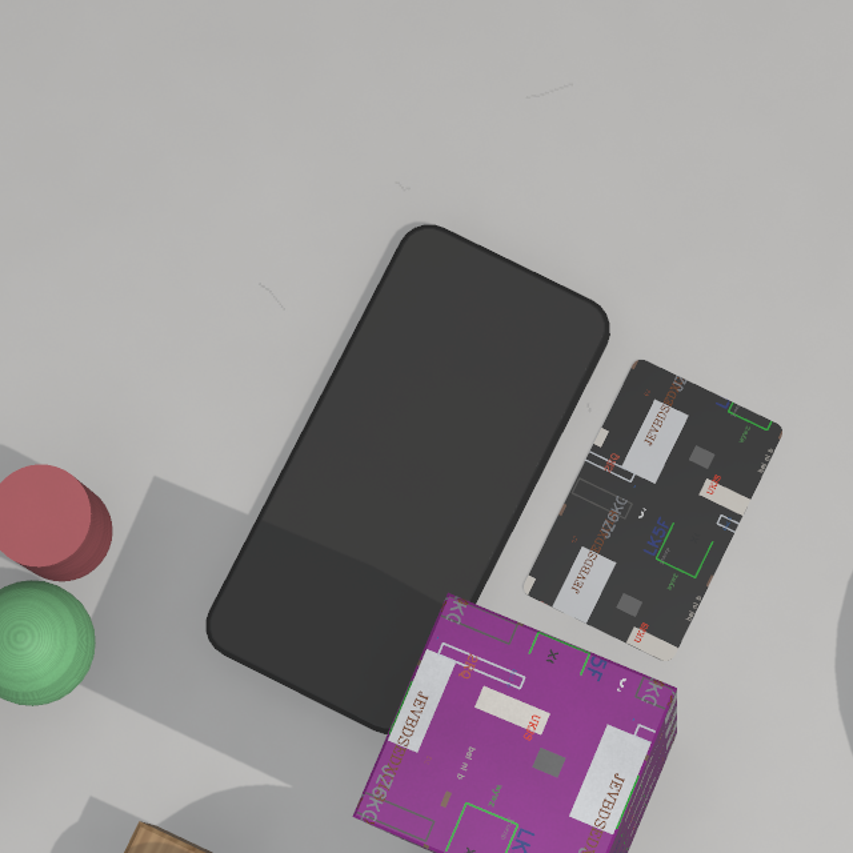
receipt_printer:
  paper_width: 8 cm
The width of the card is 5.3 cm.
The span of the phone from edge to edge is 7.5 cm.
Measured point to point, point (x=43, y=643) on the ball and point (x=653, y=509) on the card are 20 cm apart.
